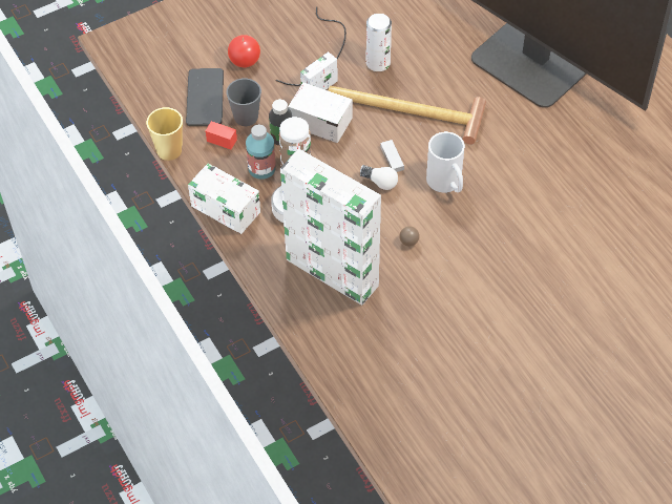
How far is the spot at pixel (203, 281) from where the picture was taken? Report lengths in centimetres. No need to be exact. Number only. 389
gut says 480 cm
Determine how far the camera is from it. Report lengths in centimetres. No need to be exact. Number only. 389
